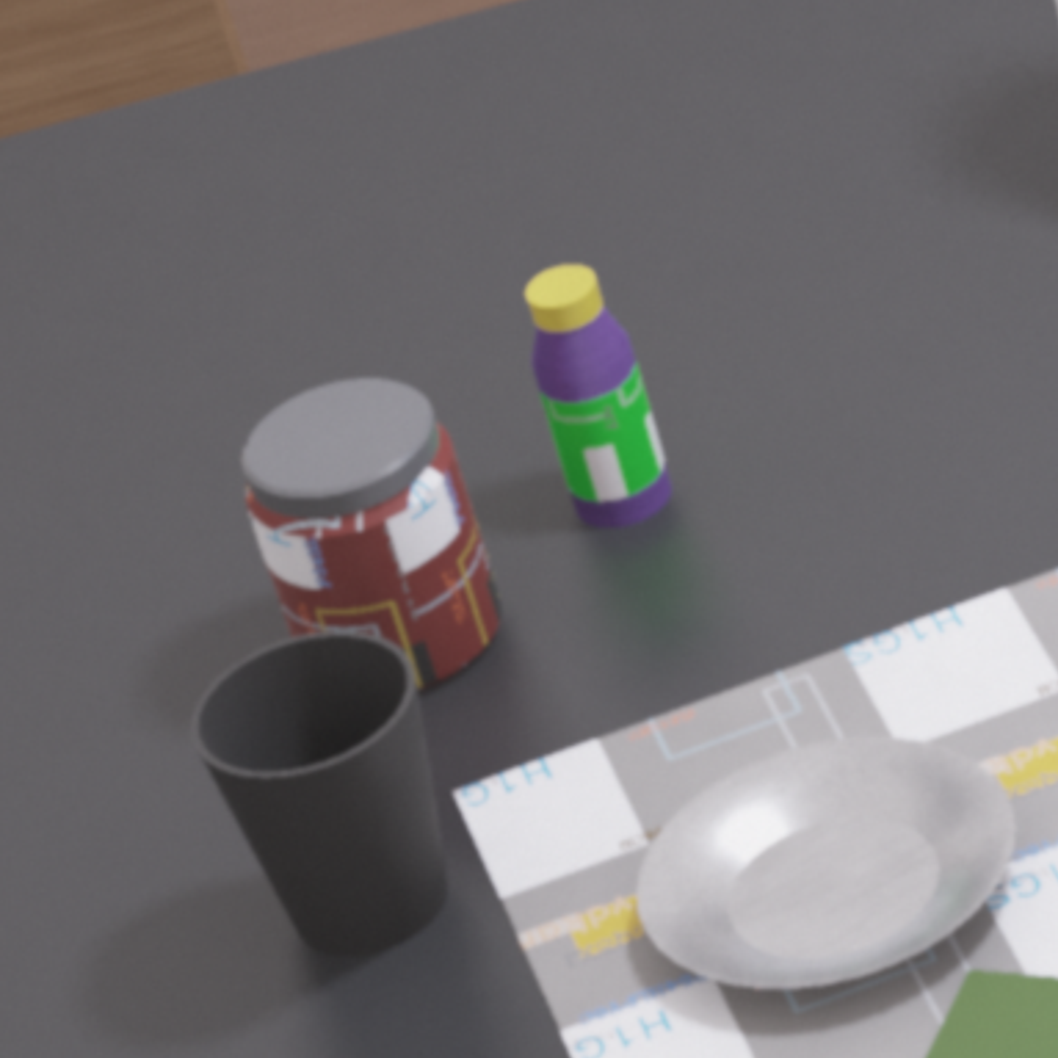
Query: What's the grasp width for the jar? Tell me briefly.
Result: The span of the jar from edge to edge is 0.09 m.
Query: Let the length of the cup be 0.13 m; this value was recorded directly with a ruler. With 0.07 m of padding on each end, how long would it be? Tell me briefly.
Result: It works out to 0.27 m.
